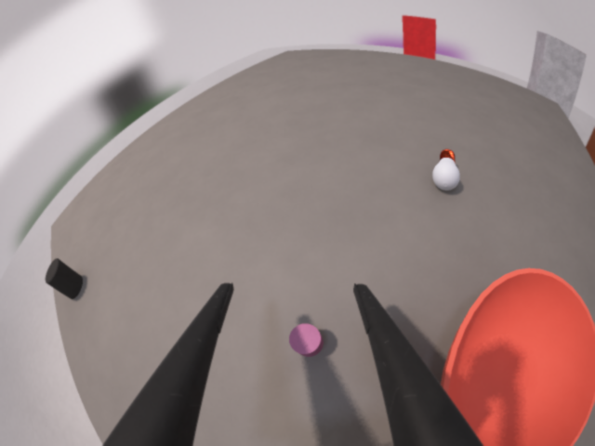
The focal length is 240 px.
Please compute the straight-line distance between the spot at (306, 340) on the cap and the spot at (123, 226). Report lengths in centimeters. 28.1
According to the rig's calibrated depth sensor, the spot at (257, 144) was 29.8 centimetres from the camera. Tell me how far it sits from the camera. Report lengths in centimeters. 29.8
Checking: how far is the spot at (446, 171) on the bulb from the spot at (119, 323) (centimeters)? 33.5
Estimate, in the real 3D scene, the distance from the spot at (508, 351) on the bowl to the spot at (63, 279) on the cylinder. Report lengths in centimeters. 43.2
